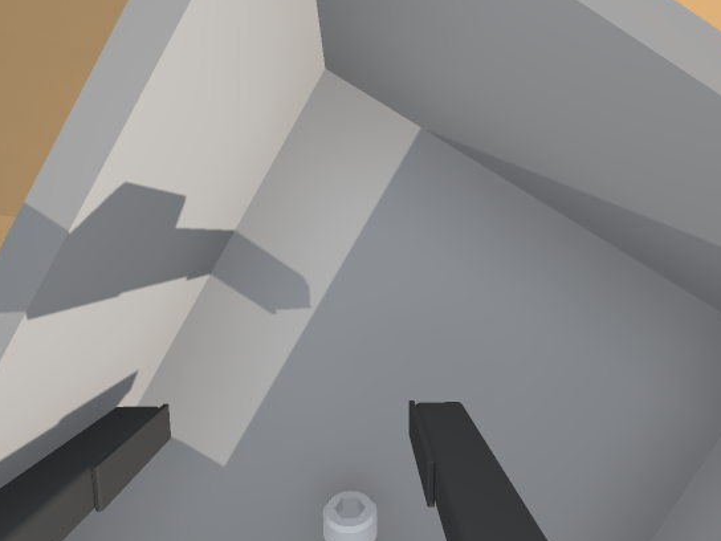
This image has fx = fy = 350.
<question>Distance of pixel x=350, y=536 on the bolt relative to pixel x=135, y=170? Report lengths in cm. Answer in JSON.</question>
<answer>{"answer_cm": 12}</answer>
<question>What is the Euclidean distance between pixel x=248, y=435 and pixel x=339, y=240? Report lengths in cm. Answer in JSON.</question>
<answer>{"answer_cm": 8}</answer>
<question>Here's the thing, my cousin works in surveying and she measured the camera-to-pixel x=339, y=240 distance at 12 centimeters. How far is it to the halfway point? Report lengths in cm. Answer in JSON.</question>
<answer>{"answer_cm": 6}</answer>
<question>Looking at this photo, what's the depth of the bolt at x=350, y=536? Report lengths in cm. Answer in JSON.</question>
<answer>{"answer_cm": 11}</answer>
